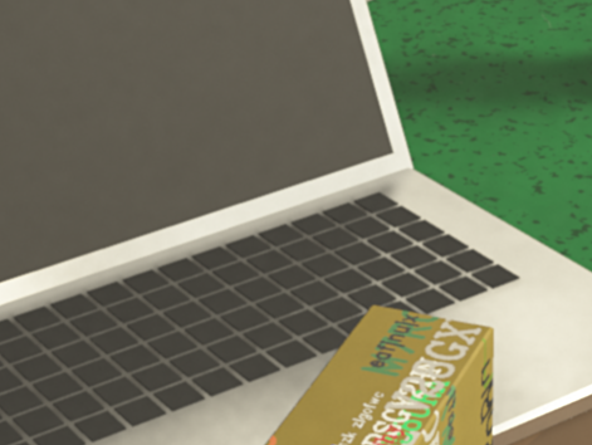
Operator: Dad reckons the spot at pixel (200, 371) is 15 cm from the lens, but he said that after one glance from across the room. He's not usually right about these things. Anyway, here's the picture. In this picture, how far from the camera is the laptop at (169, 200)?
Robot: approx. 94 cm
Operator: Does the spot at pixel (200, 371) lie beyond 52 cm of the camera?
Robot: yes
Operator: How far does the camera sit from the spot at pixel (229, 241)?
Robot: approx. 94 cm
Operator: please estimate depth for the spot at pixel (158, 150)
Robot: approx. 94 cm
